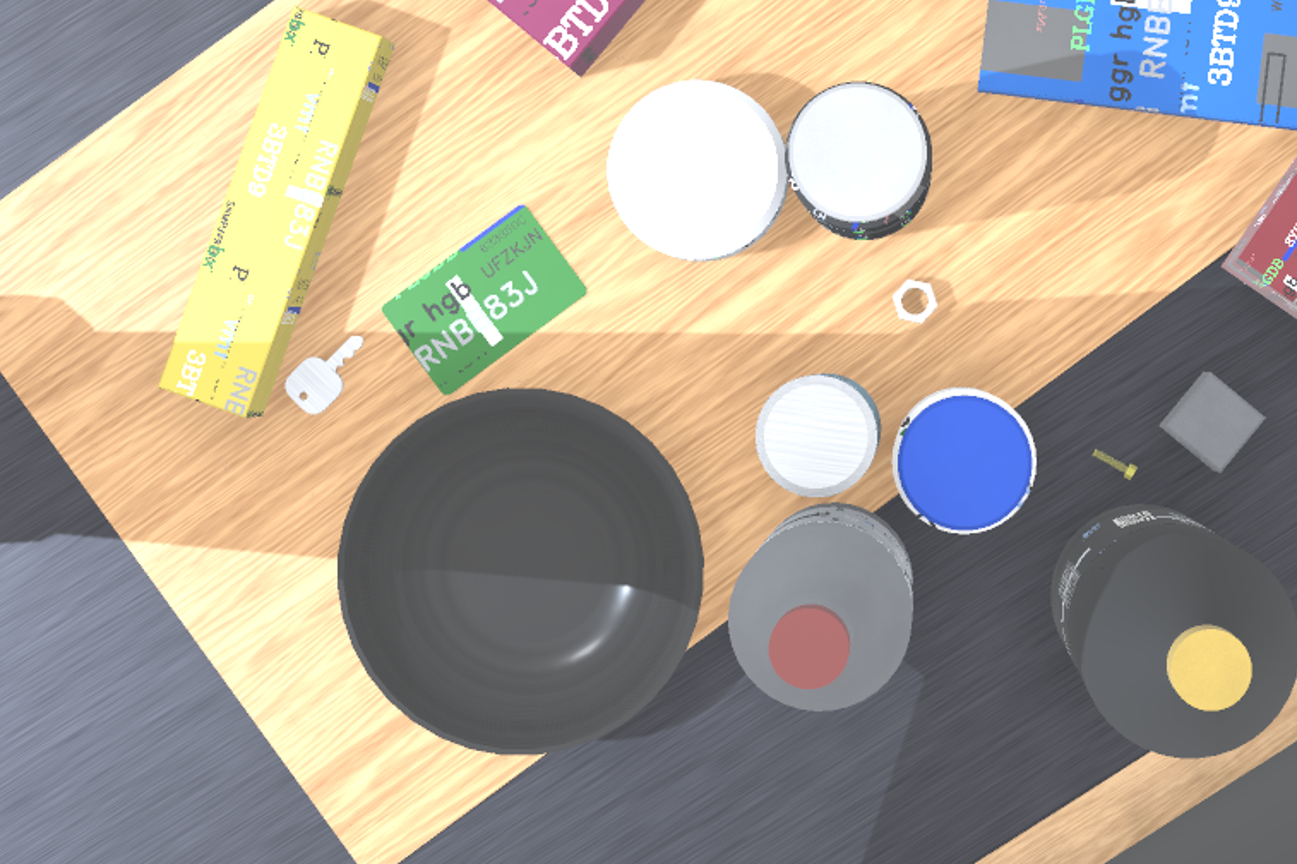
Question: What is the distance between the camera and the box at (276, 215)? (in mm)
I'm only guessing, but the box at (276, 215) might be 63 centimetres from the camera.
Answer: 1283 mm

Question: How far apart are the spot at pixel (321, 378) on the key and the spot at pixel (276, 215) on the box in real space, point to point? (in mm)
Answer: 84 mm

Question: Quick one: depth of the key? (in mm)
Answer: 1313 mm

